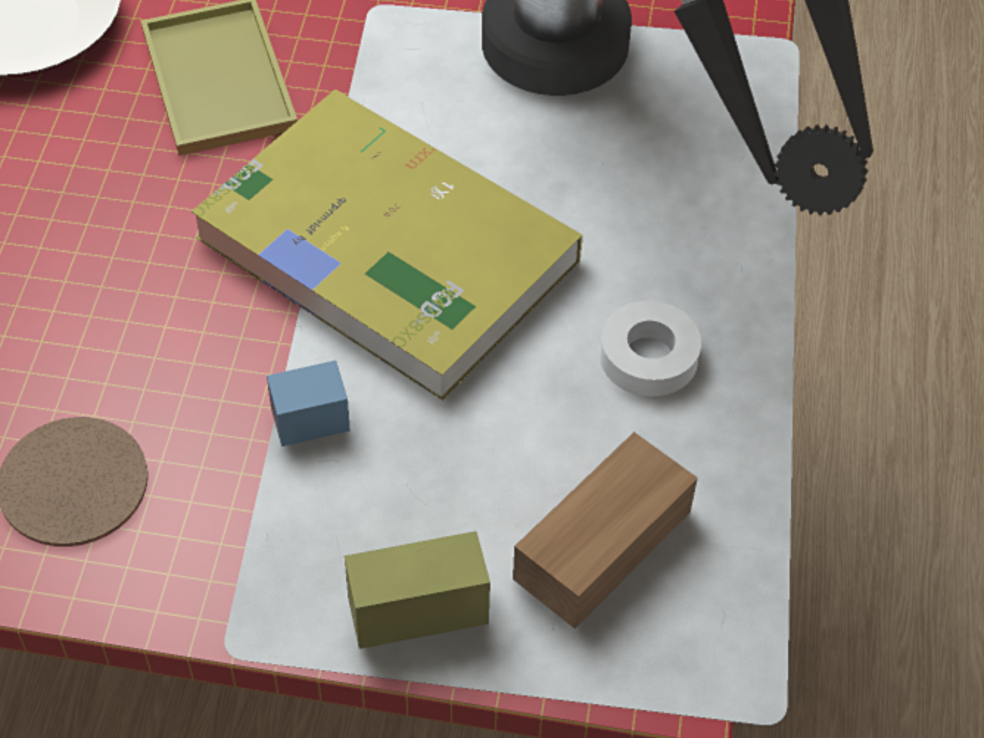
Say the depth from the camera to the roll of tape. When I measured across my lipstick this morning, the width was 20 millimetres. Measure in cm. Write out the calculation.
Actual size ~ 6.6 cm
Edge pixels: (600, 348), (700, 348)
Size in pixels = 700 - 600 = 100 px
Focal length ~ 1770 px
Depth = focal length * actual size / size in pixels = 1770 * 6.6 / 100 = 116.8 cm
